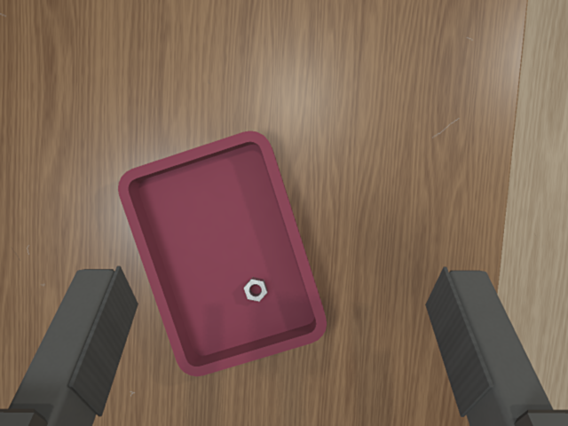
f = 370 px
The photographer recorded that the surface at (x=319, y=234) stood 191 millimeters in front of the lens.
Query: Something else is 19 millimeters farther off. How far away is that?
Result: Going by the figure you gave, it's 210 millimeters.
